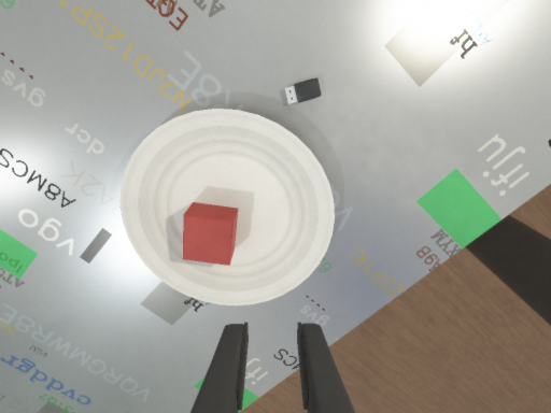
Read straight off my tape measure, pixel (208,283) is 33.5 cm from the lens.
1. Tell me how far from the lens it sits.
33.5 cm.
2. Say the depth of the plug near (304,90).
26.3 cm.
